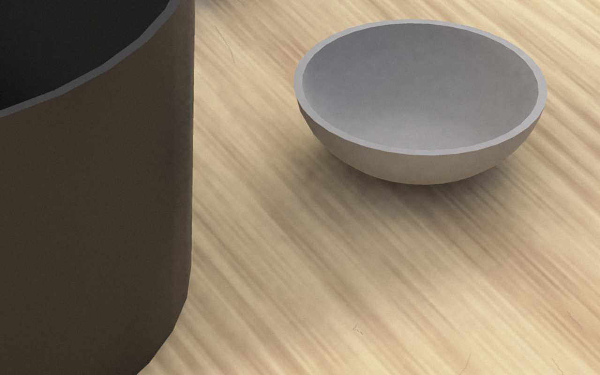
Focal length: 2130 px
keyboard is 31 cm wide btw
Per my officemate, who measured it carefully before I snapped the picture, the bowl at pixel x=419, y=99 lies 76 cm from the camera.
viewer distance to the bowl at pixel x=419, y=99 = 76 cm
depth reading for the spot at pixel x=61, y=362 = 61 cm
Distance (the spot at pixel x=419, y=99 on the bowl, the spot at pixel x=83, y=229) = 20 cm
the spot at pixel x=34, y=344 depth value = 60 cm
